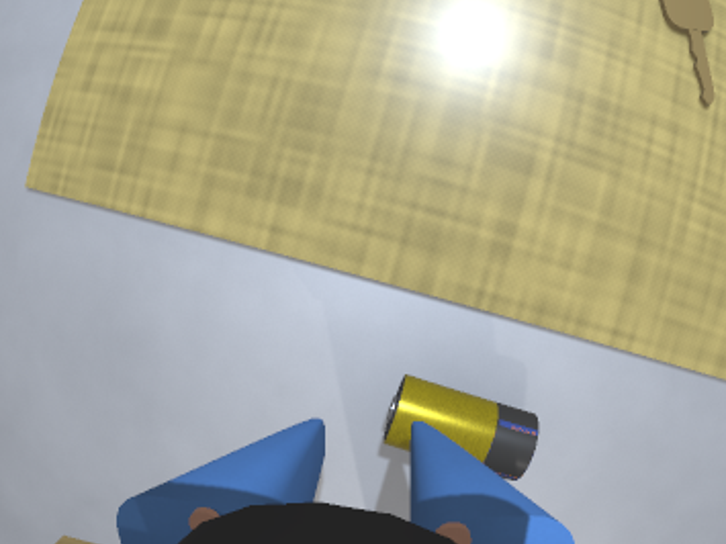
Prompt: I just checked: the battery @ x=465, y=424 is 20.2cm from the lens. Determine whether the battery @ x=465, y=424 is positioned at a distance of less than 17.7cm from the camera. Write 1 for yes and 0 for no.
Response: 0

